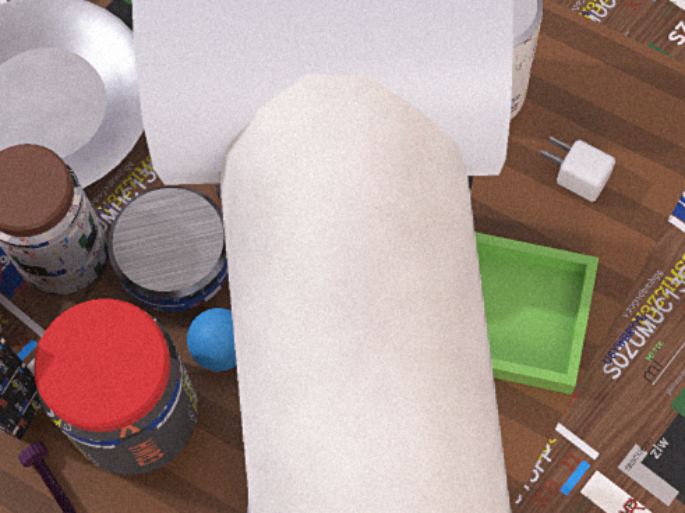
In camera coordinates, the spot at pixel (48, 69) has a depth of 102.5 centimetres.
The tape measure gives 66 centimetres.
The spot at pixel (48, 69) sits 66 centimetres from the camera.
